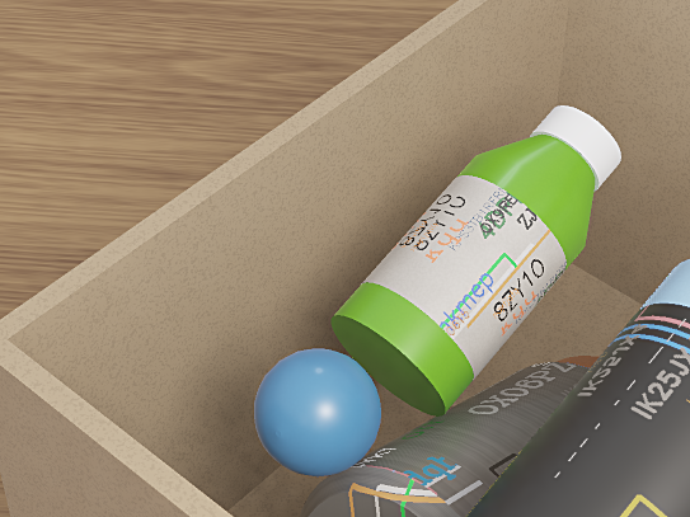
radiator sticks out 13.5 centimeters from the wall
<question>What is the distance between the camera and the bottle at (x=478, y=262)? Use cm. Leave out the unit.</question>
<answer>52.8</answer>
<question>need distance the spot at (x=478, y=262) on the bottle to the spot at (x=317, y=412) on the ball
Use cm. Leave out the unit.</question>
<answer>7.9</answer>
